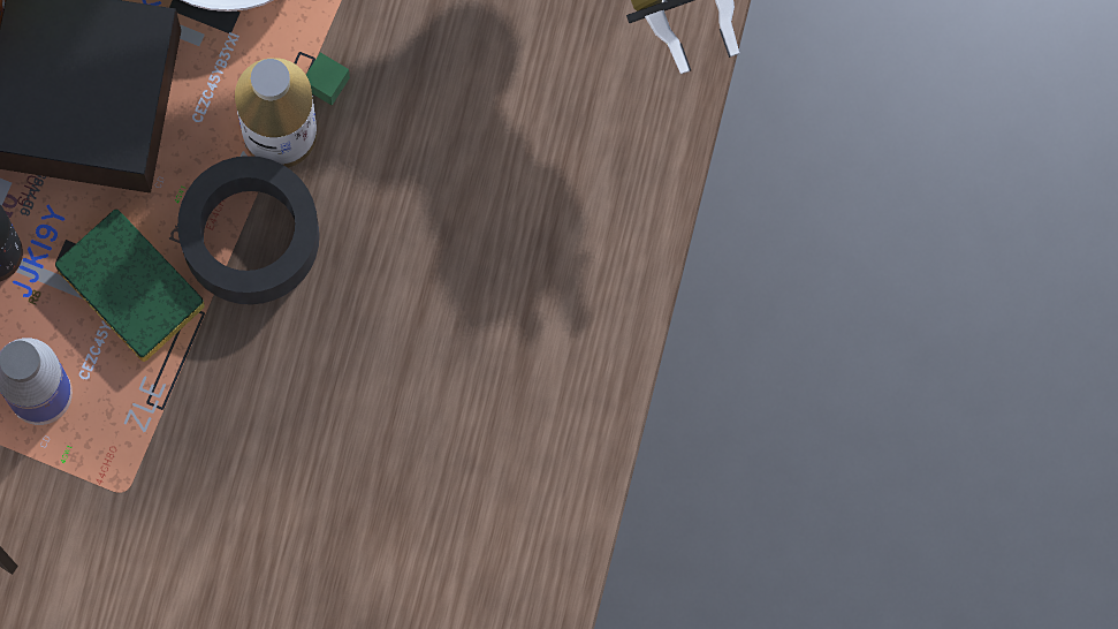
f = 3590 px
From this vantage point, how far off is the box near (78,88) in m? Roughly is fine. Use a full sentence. The box near (78,88) has a depth from the camera of 2.9 metres.
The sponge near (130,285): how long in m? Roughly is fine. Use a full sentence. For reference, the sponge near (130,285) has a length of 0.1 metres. The longest visible dimension of the sponge near (130,285) is 0.1 metres.
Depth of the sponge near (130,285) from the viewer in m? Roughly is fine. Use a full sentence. Along the camera's viewing axis, the sponge near (130,285) is 2.7 metres out.
